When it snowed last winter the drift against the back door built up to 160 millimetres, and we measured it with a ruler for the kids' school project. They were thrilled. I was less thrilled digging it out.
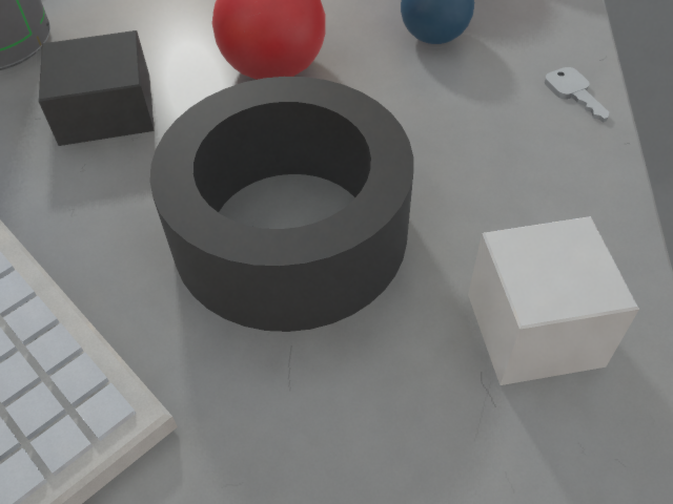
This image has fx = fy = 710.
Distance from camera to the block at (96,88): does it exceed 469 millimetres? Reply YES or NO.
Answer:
NO
